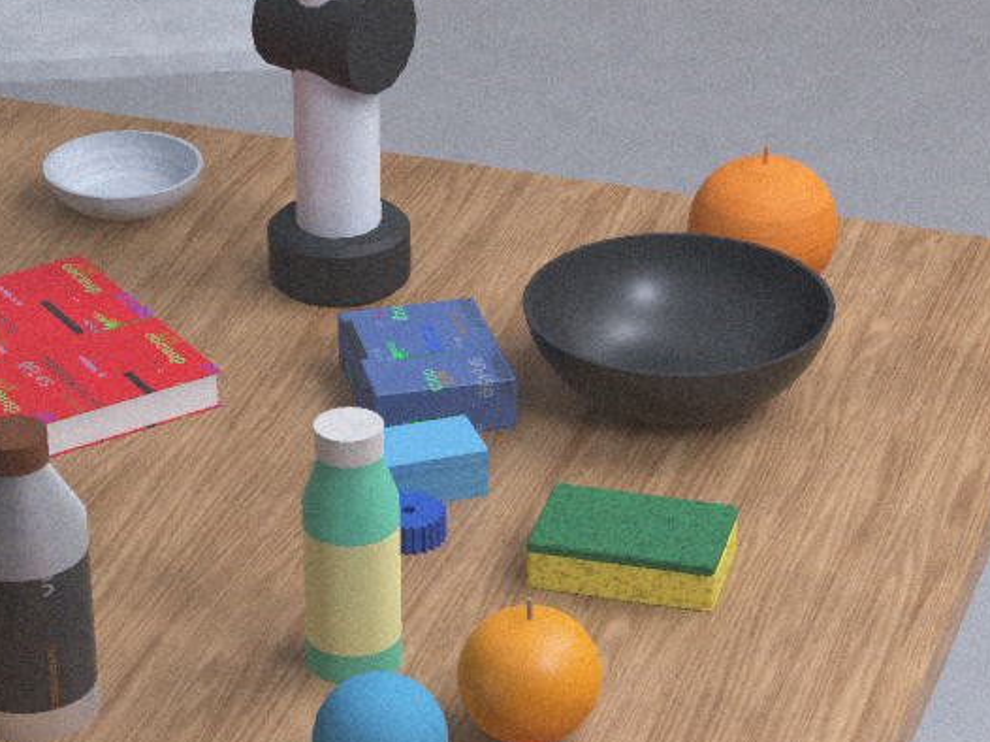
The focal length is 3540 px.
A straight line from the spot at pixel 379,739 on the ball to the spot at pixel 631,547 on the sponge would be 0.7 ft long.
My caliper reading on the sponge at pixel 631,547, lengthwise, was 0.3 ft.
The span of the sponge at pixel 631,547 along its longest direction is 0.3 ft.
